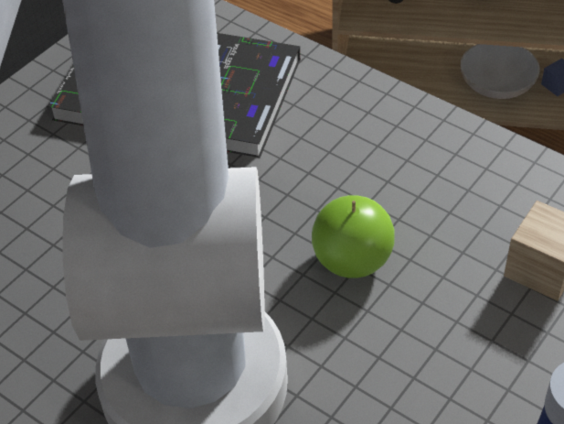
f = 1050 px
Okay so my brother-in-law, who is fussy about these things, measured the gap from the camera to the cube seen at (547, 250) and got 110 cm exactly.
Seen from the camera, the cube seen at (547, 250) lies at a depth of 110 cm.
